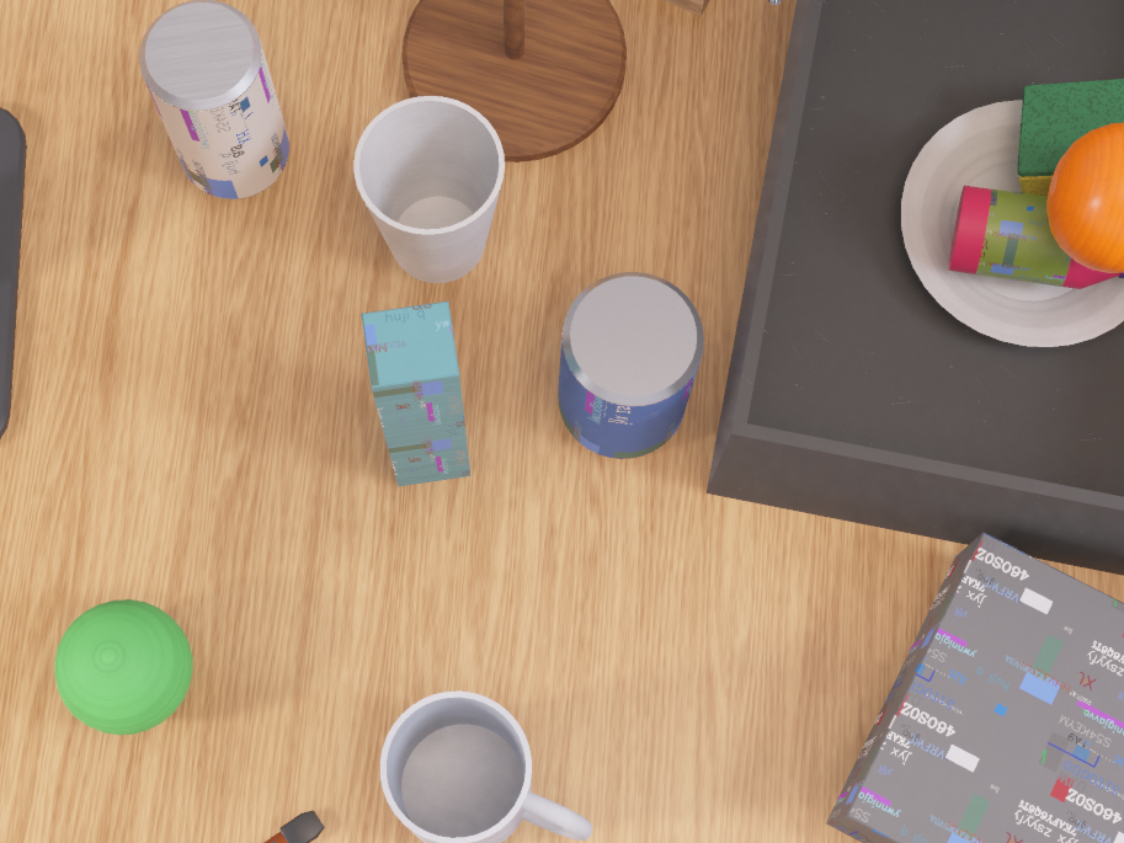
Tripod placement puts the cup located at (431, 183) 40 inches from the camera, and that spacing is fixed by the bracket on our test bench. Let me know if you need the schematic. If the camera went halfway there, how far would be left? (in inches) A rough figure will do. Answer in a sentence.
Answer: Going by the figure you gave, it's 20 inches.
